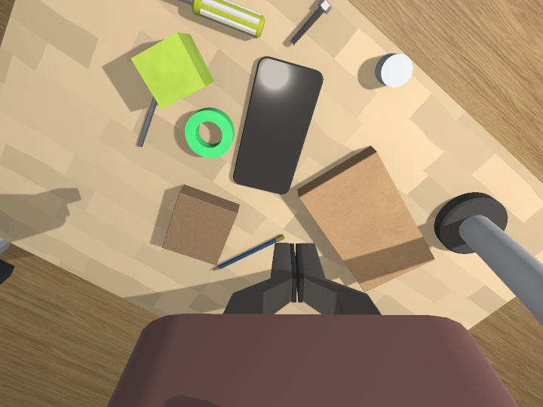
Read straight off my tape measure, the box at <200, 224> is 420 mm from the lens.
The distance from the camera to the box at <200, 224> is 420 mm.
